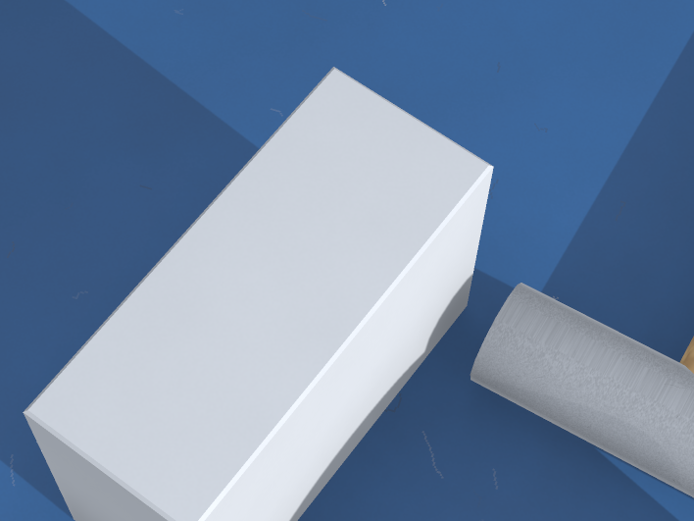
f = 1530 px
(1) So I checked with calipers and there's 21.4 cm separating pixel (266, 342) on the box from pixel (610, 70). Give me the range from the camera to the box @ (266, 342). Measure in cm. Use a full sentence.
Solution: Measured from the camera, the box @ (266, 342) is 40.9 cm away.
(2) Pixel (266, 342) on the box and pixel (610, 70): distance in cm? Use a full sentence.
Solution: The 3D distance between pixel (266, 342) on the box and pixel (610, 70) comes to 21.4 cm.
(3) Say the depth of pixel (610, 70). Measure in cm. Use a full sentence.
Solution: The depth of pixel (610, 70) is 56.3 cm.
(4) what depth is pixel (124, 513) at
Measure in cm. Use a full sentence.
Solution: Pixel (124, 513) has a depth from the camera of 41.7 cm.
